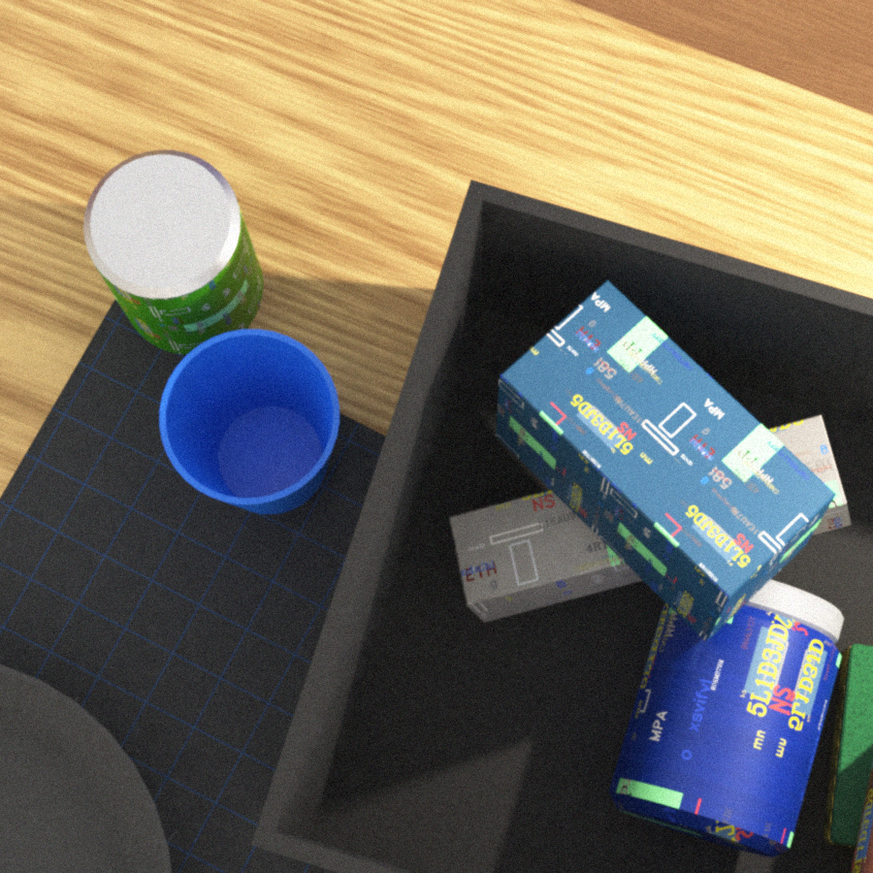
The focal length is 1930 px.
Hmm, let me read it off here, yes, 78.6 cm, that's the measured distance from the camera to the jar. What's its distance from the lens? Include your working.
Depth = 78.6 cm (as stated)
No estimate is needed, so the answer is 78.6 cm.
